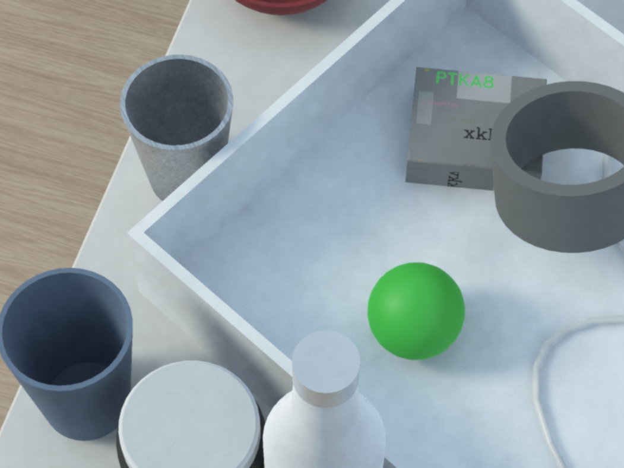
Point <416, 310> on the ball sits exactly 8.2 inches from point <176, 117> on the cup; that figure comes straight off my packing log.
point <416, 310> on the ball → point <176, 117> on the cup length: 8.2 inches
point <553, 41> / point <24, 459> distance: 16.8 inches
